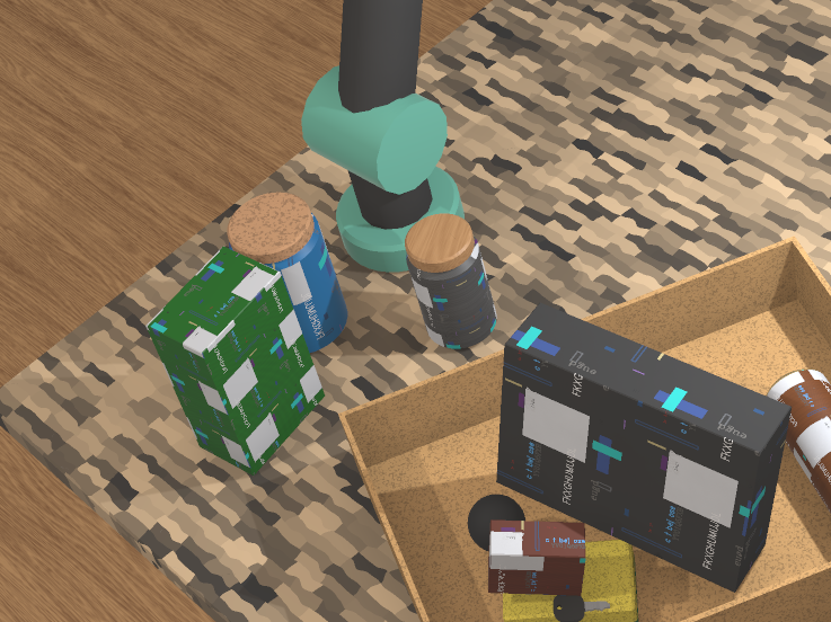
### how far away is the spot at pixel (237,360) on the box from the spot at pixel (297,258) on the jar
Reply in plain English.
I'd say 0.12 m.

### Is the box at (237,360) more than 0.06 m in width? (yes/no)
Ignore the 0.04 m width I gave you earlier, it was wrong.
Yes

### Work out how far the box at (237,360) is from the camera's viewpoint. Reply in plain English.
Somewhere near 1.63 m.

